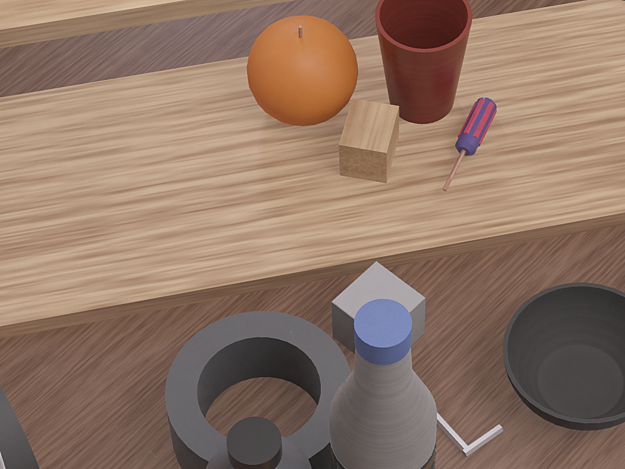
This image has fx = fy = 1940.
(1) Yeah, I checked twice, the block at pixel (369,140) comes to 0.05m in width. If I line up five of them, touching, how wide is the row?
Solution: It works out to 0.25m.
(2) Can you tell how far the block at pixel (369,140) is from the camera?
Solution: It's 1.65m away.
